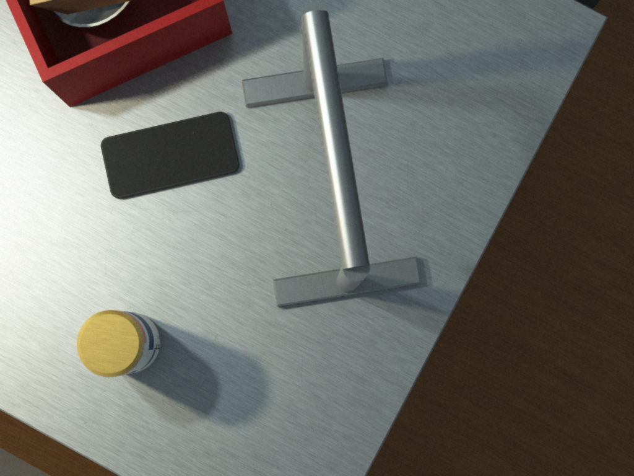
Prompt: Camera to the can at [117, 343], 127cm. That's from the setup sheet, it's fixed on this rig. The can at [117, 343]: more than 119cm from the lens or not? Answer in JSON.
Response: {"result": true}

